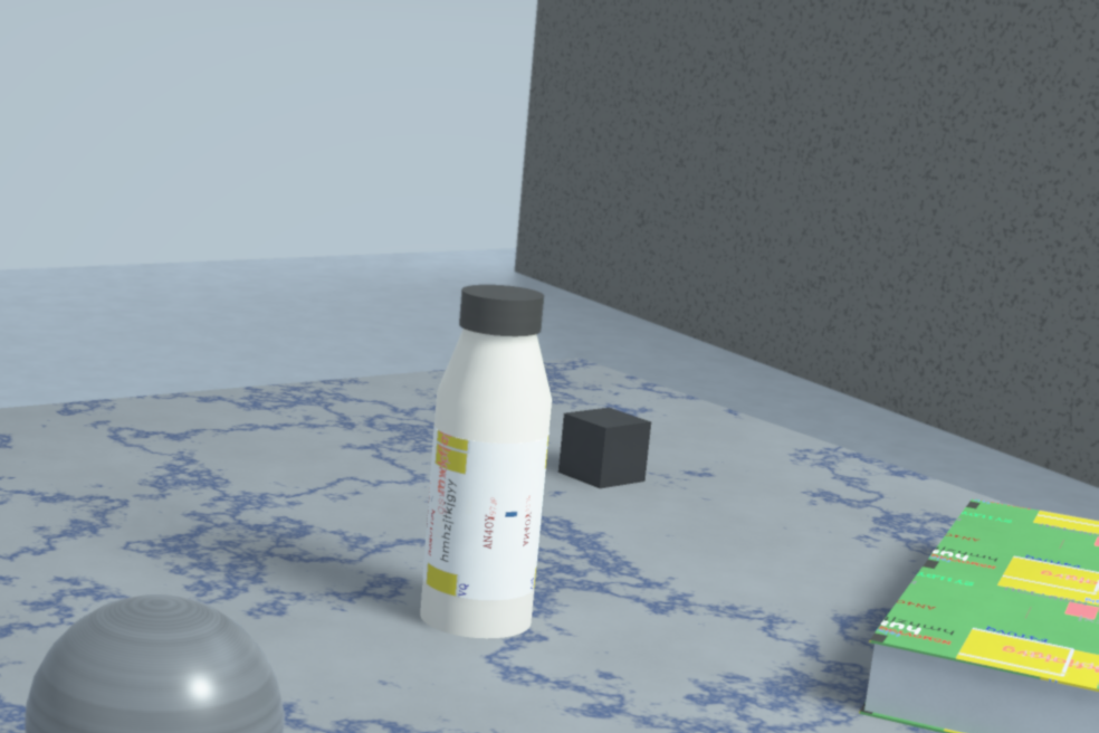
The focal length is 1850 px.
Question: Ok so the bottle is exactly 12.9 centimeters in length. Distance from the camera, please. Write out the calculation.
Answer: Physical span = 12.9 cm (your figure)
Edges: (473, 637), (503, 285)
Apparent span = √((503 - 473)² + (637 - 285)²) = 353 px
Depth = focal length · physical span / apparent span = 1850 · 12.9 / 353 = 67.6 cm
